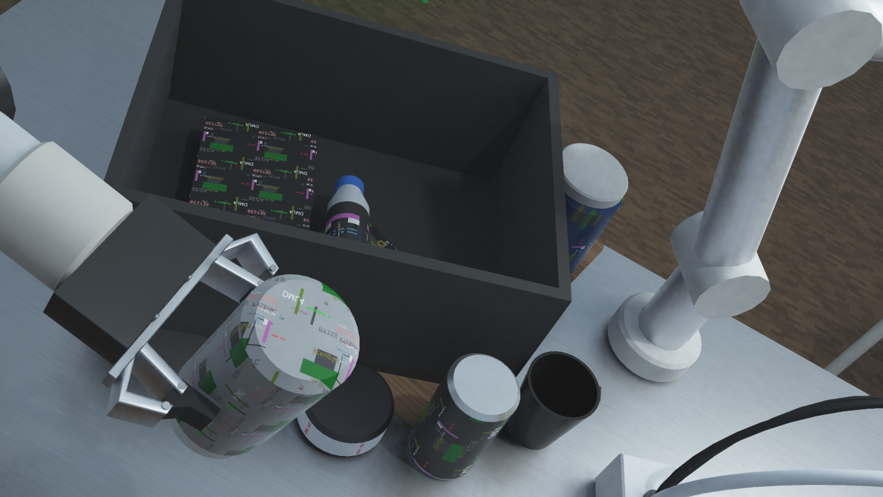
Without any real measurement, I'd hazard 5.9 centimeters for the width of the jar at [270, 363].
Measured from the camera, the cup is 97 centimeters away.
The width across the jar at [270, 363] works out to 6.8 centimeters.
